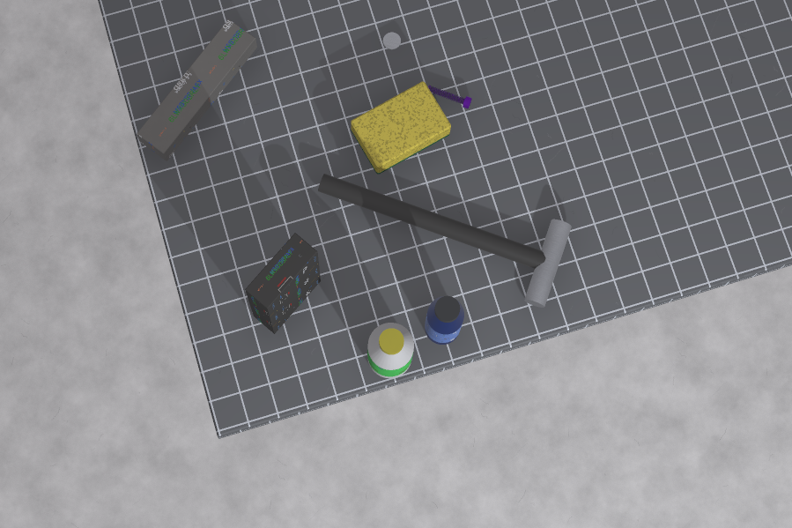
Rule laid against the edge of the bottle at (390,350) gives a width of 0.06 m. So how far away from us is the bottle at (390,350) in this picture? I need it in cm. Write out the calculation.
Actual span = 6.0 cm (as stated)
Endpoints: (367, 350), (413, 350)
Span in pixels = 413 - 367 = 46 px
Focal length ≈ 1770 px
Distance = focal length · actual span / span in pixels = 1770 · 6.0 / 46 = 230.9 cm
